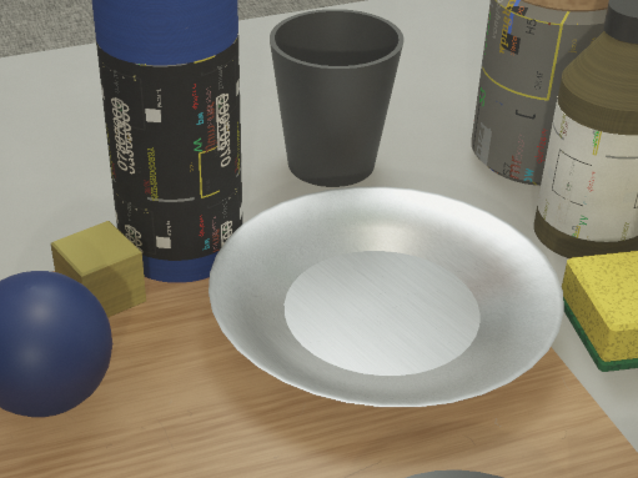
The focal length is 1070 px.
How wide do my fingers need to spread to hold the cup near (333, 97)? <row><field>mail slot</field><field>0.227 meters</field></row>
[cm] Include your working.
Distance from the camera ≈ 61.4 cm
Edges: (276, 83), (387, 109)
Span in pixels = √((387 - 276)² + (109 - 83)²) = 114 px
Real span = distance from the camera × span in pixels / focal length = 61.4 × 114 / 1070 = 6.5 cm
